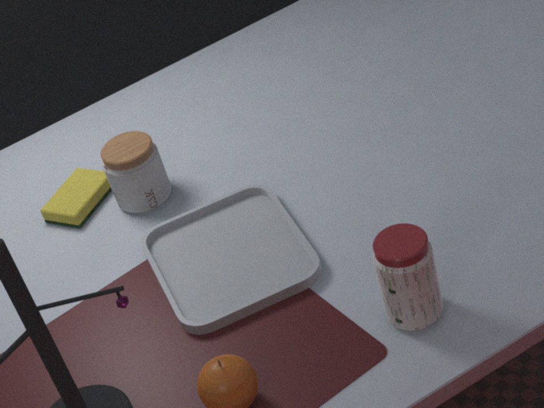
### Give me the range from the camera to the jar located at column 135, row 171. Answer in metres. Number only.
1.68

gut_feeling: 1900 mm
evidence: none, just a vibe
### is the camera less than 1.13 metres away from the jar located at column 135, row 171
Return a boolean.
false

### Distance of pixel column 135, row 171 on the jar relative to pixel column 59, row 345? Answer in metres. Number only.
0.28

